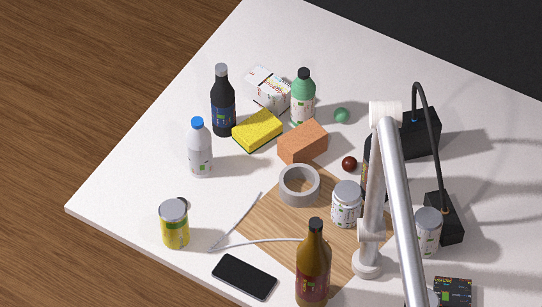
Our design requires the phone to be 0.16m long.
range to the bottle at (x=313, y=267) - 2.38m
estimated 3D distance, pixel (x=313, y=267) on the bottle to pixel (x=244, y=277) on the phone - 0.25m
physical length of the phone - 0.14m
